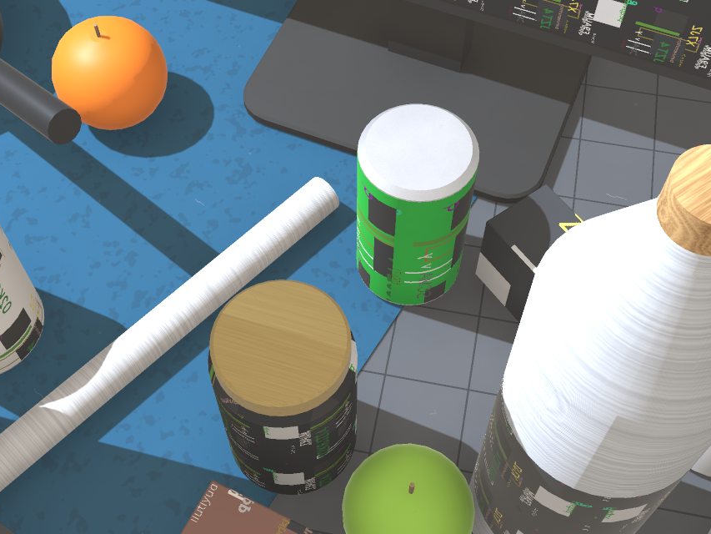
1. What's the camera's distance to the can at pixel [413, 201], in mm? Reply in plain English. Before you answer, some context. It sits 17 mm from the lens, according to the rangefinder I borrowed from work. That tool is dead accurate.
That 17 mm doesn't fit this picture. I'd estimate 524 mm.
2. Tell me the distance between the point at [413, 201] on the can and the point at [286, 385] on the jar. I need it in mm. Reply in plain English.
~126 mm
